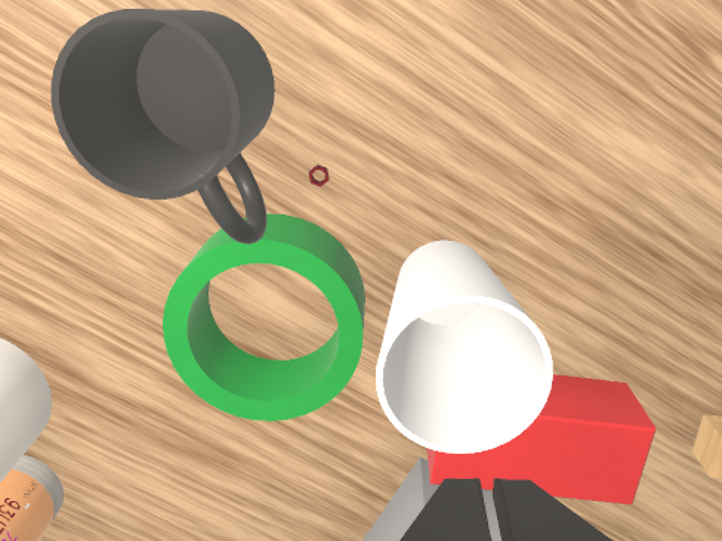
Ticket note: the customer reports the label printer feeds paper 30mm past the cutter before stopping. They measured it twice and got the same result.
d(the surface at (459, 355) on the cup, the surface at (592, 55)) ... 167mm
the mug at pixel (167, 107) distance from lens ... 375mm
